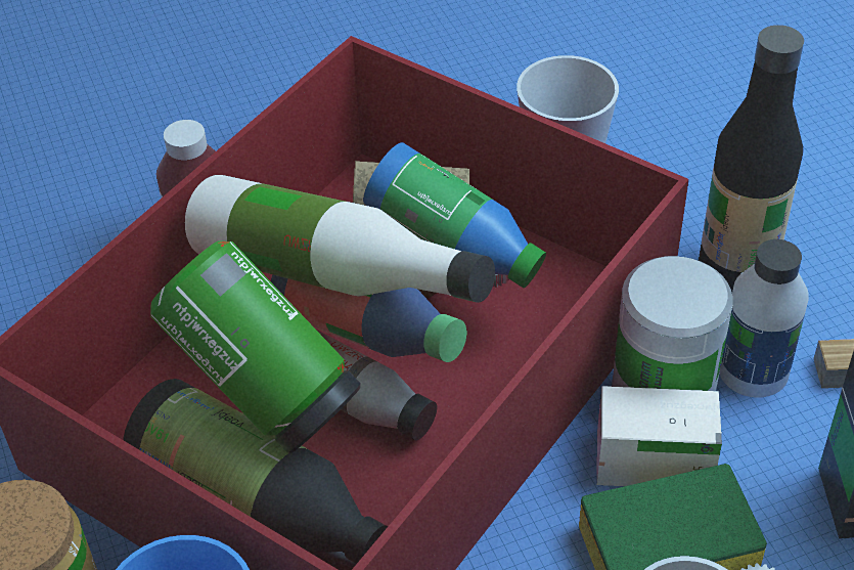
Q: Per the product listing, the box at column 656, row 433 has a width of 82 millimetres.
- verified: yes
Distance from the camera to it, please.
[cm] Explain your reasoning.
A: True size ≈ 8.2 cm (given)
Endpoints: (597, 435), (721, 435)
Size in pixels = 721 − 597 = 124 px
Focal length ≈ 1440 px
Depth = focal length × true size ÷ size in pixels = 1440 × 8.2 ÷ 124 = 95.2 cm
